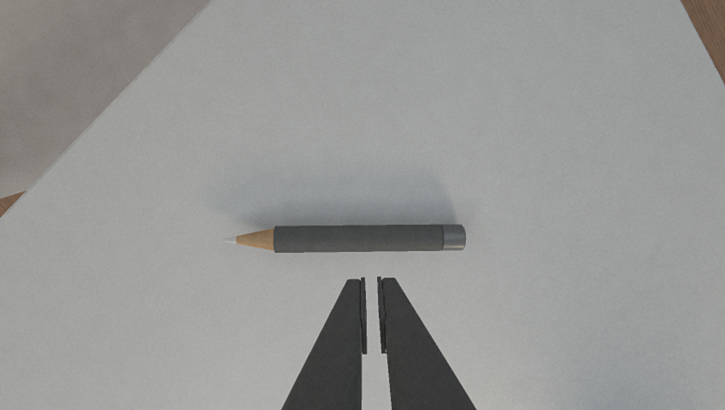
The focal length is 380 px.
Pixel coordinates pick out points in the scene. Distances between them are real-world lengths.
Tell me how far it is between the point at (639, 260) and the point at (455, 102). 155 mm
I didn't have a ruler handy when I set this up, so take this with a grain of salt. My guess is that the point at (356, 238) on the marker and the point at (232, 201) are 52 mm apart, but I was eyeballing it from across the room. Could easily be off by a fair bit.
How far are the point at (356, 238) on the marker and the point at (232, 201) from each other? 74 mm
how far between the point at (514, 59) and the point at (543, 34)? 18 mm
